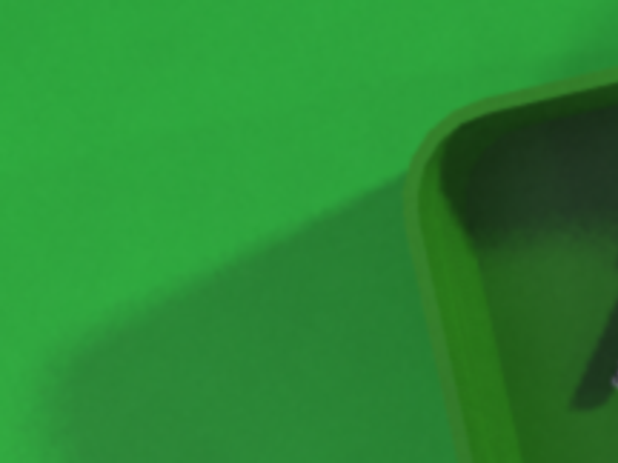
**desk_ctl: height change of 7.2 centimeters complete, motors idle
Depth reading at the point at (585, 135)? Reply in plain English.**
About 33.2 centimeters from the camera.

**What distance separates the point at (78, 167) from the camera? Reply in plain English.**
Close to 36.5 centimeters.

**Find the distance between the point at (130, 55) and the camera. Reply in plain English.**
Maybe 36.1 centimeters.

